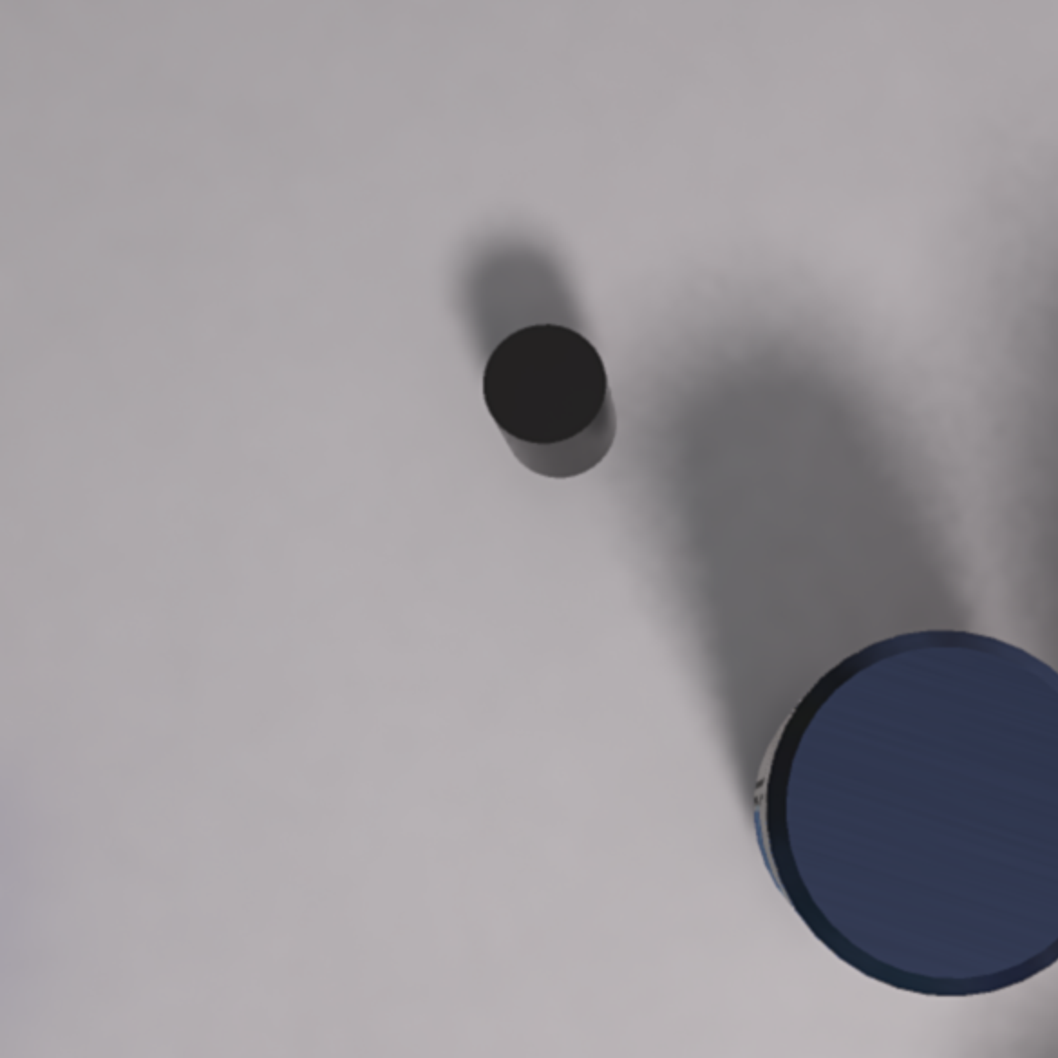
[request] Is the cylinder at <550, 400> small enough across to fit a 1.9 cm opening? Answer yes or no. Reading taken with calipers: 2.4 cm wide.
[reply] No
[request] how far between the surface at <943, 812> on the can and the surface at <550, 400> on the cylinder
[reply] 12.1 cm
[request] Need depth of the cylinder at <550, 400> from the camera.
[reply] 31.2 cm
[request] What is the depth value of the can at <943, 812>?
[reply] 24.4 cm
